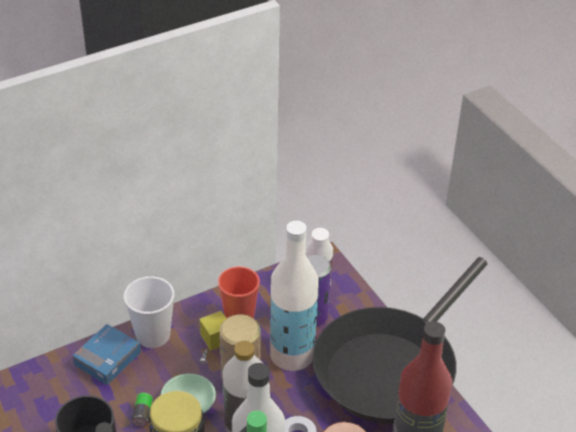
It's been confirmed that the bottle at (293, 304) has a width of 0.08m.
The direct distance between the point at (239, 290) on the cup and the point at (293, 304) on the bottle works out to 0.23m.
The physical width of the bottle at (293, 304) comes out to 0.08m.
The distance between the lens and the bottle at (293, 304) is 1.98m.
